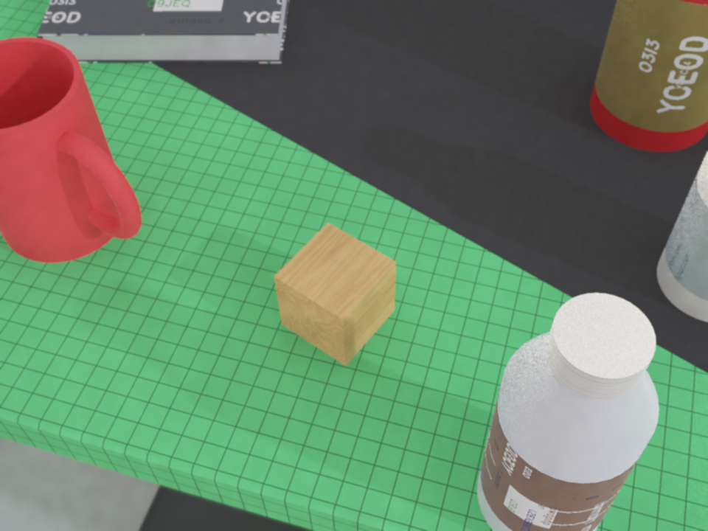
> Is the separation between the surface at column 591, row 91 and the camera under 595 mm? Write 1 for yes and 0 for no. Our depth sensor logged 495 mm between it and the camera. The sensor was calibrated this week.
1
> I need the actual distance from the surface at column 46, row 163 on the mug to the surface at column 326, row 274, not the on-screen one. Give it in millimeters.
About 136 mm
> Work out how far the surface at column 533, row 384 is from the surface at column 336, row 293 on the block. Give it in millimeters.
About 120 mm
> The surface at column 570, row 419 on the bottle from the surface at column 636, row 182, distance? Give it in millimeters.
About 231 mm
